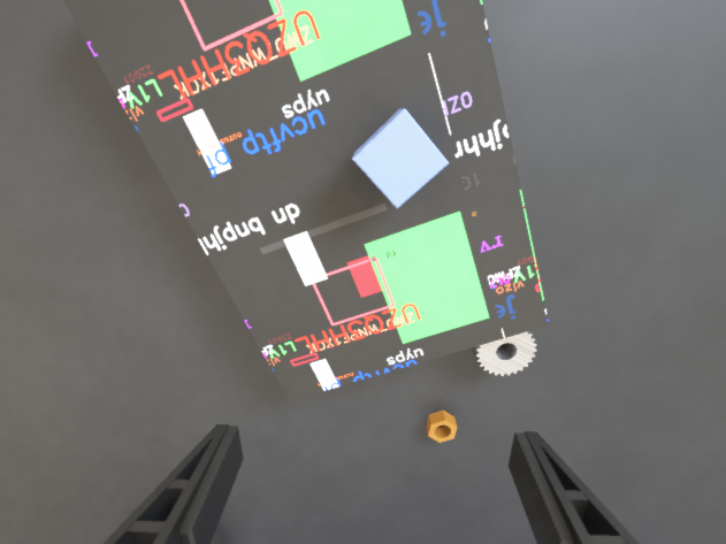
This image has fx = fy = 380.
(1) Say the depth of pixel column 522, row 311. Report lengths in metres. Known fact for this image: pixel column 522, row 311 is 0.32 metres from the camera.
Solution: 0.32
